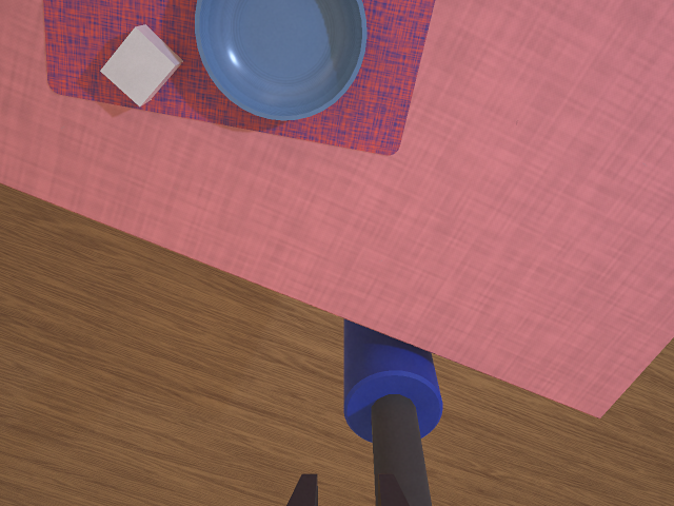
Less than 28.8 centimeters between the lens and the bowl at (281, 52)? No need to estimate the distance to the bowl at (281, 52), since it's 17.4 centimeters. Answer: yes
